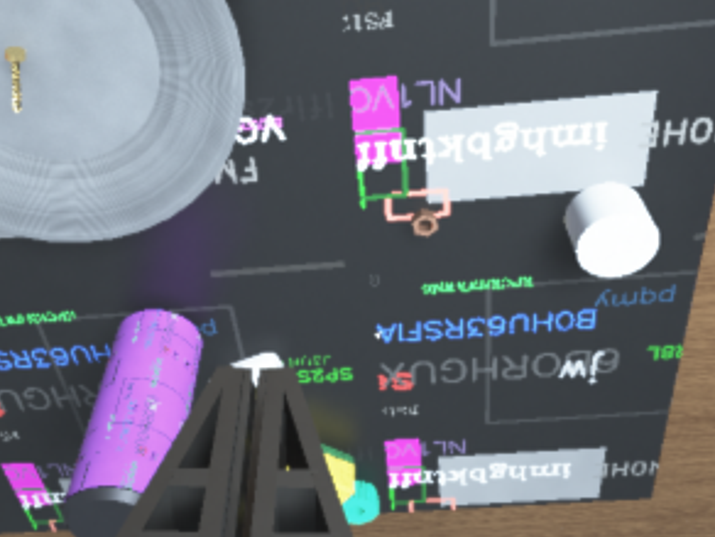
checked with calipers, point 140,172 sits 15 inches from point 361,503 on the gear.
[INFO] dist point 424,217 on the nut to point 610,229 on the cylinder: 5 inches
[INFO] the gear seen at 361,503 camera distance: 29 inches
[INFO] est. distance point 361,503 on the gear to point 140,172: 15 inches
